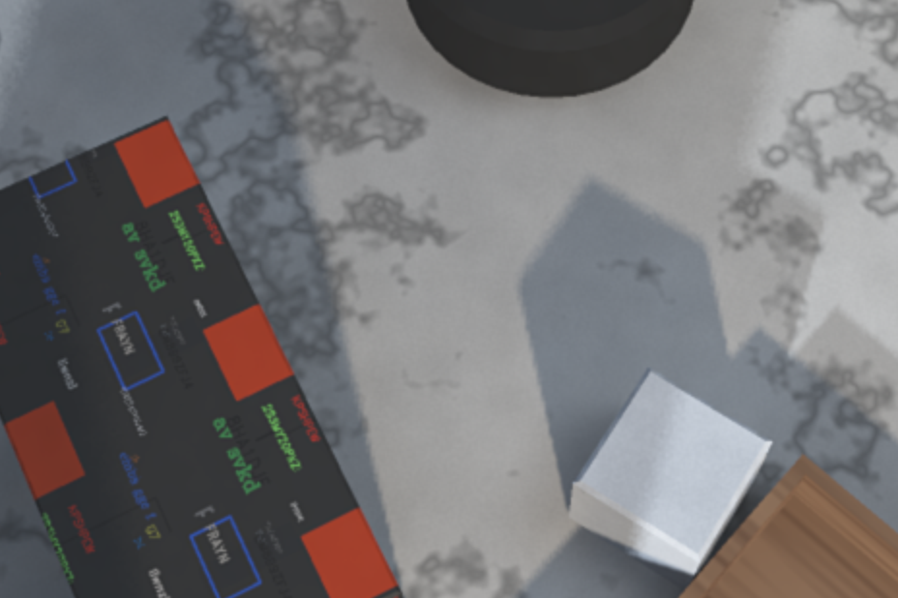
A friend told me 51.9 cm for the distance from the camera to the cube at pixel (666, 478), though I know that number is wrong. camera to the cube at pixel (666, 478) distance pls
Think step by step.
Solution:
Actual span ≈ 3.6 cm
Endpoints: (601, 439), (731, 517)
Apparent span = √((731 - 601)² + (517 - 439)²) = 152 px
Focal length ≈ 1770 px
Distance = focal length · actual span / apparent span = 1770 · 3.6 / 152 = 41.9 cm
